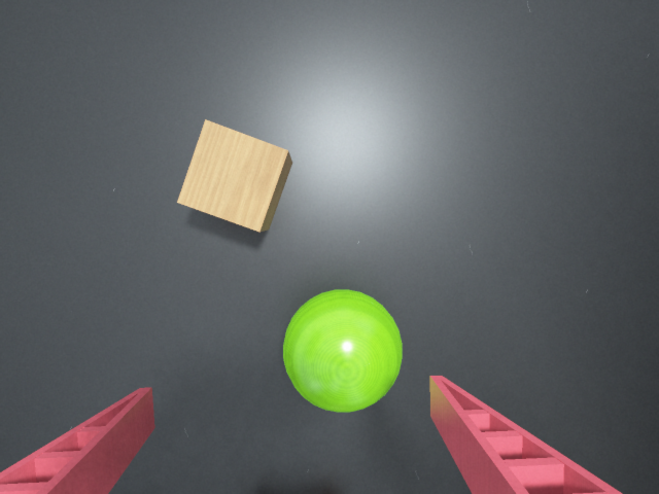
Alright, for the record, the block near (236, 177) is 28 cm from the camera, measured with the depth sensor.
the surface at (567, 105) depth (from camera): 35 cm.
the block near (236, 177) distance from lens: 28 cm.
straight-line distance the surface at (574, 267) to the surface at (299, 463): 31 cm.
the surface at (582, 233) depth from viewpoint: 36 cm.
